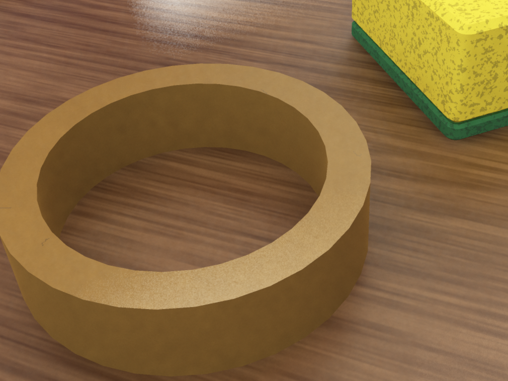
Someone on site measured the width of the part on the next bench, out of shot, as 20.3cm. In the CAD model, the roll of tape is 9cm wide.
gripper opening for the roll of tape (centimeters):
9
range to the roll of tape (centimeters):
17.5
